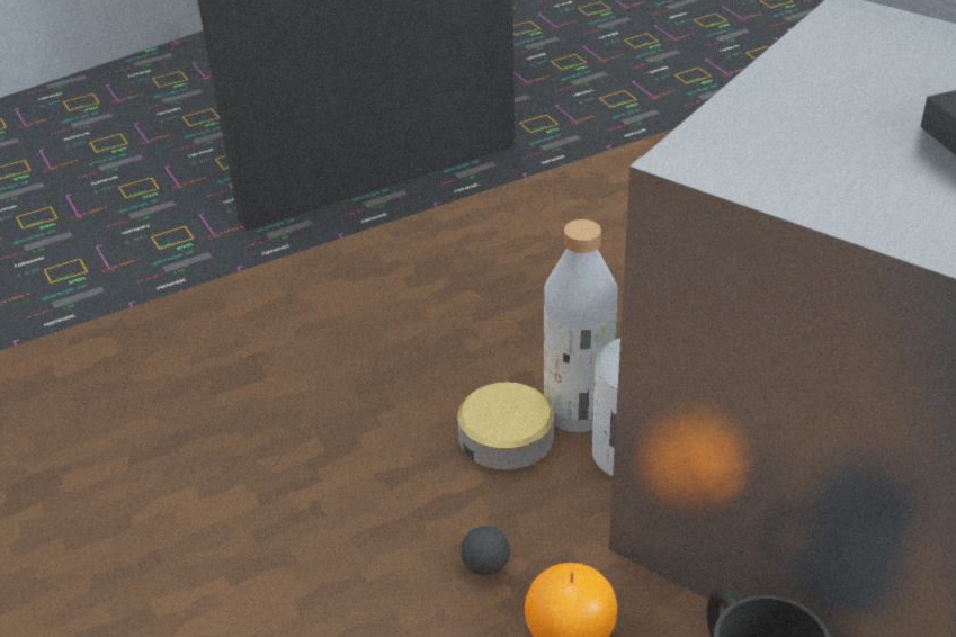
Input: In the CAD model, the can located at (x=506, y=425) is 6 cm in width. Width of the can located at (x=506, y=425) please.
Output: 6 cm
